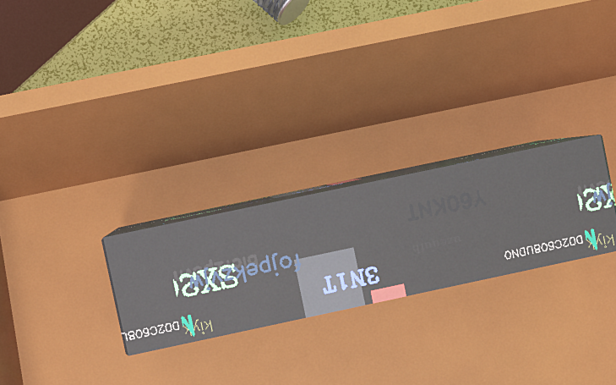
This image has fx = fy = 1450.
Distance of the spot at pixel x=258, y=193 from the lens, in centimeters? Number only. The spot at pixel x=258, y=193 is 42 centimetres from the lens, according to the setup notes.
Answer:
42
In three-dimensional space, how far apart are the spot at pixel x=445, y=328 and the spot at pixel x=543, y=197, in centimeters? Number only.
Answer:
7
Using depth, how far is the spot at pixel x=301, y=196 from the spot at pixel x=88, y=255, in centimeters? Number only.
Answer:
9.5
